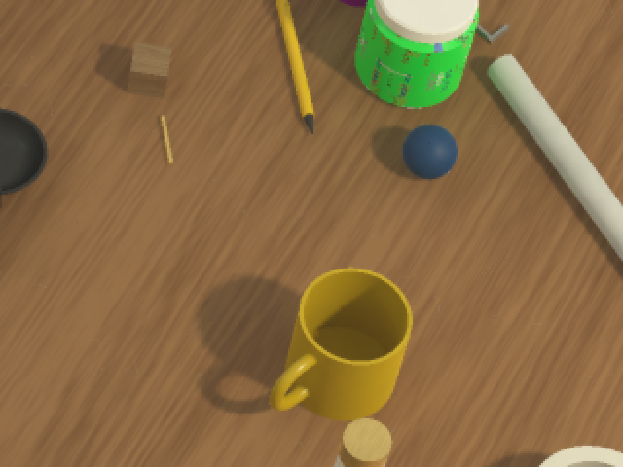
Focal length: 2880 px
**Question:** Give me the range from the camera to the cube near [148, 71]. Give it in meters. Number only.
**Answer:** 2.22

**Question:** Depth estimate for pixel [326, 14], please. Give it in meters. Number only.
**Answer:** 2.31

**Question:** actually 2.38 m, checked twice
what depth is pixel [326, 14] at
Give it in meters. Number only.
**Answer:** 2.38

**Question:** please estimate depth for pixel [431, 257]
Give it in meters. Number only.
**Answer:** 2.26

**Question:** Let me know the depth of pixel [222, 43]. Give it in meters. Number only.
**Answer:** 2.35

